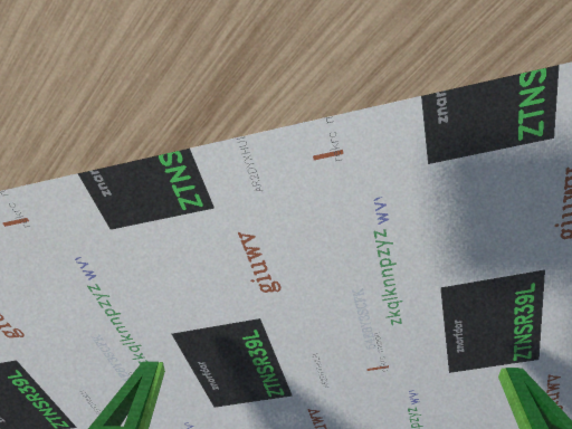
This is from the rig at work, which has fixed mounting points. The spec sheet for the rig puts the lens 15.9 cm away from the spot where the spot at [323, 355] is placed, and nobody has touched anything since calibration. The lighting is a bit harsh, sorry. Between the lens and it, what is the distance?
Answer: 15.9 cm.
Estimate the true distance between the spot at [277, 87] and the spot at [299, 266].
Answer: 5.3 cm.
